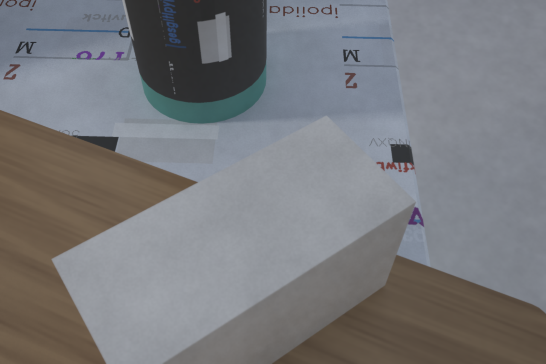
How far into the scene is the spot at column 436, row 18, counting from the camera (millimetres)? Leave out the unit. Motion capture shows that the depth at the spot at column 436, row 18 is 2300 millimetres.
2300

